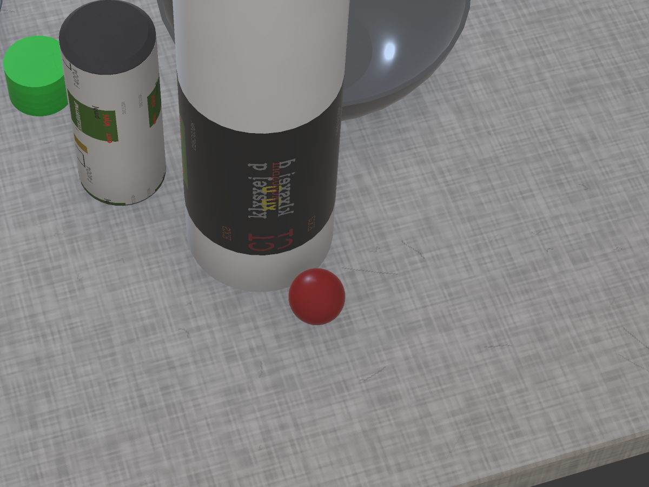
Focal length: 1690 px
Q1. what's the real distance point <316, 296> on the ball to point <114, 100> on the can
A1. 158 mm

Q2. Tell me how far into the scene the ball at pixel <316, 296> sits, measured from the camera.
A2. 956 mm

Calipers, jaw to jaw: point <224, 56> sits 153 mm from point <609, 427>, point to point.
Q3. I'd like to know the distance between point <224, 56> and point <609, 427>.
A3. 153 mm

